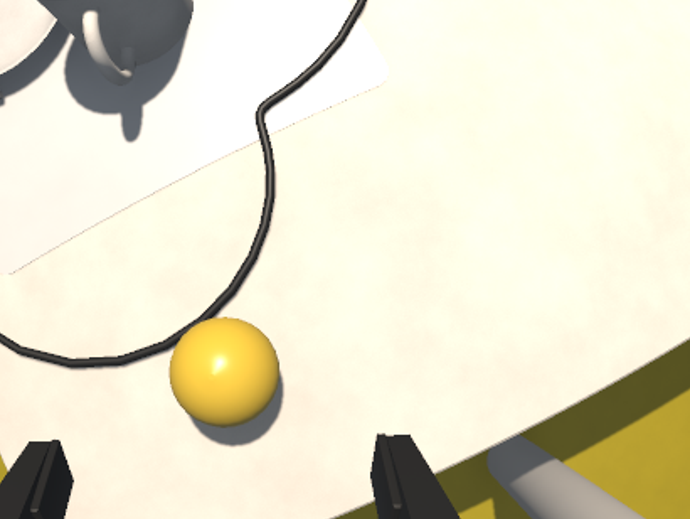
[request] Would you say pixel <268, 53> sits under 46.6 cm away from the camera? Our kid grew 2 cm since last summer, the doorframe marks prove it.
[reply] yes
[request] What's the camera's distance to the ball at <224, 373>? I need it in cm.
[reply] roughly 30.9 cm
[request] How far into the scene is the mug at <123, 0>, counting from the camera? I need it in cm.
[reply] roughly 31.8 cm
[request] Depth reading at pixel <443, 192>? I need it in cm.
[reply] roughly 38.6 cm
